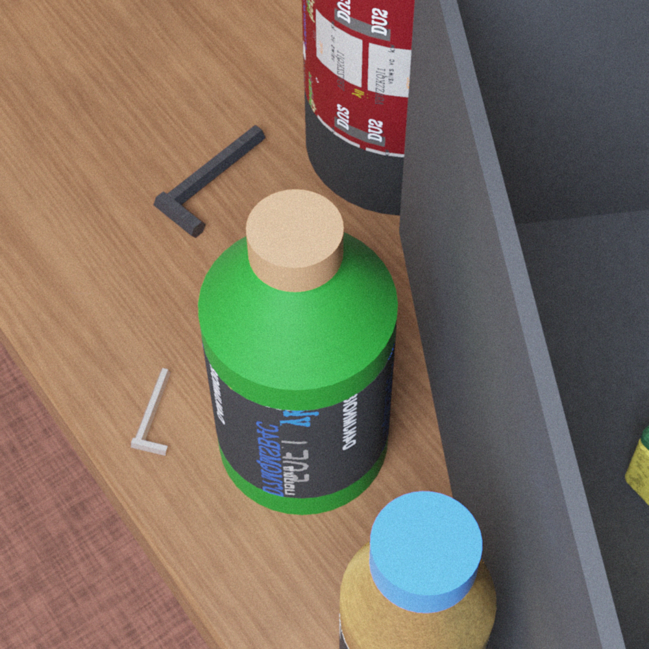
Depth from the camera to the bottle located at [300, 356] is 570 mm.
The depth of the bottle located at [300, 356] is 570 mm.
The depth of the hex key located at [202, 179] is 789 mm.
